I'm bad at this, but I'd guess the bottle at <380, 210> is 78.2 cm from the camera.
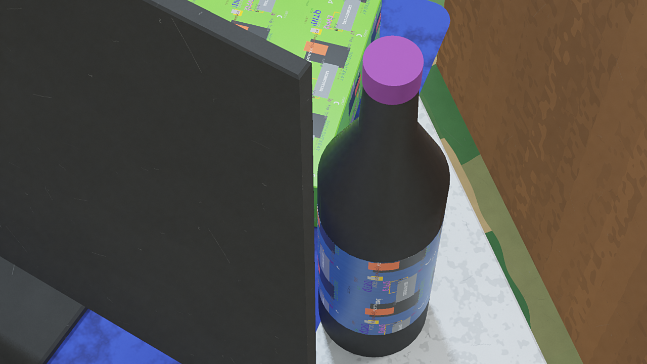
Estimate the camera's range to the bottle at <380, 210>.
Approx. 70.3 cm.

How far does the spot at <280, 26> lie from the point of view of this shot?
Approx. 93.8 cm.

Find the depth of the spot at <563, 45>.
Approx. 127.4 cm.

